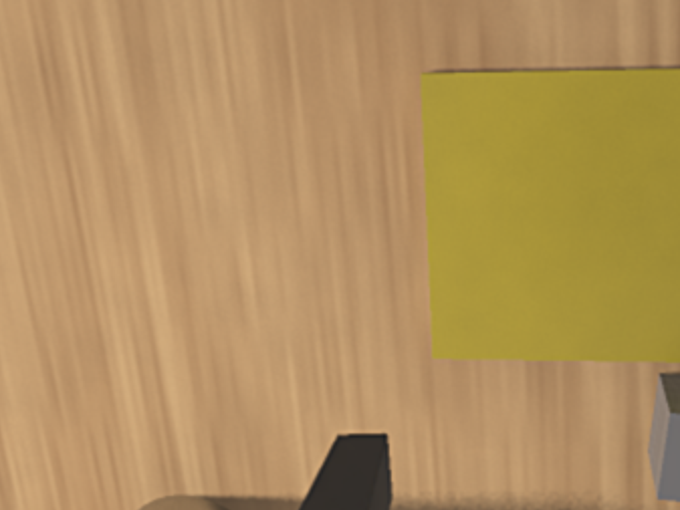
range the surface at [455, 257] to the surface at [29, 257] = 5.3 inches
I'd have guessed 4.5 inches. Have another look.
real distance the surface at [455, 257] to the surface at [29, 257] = 5.3 inches
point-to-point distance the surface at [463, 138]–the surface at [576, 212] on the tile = 1.5 inches
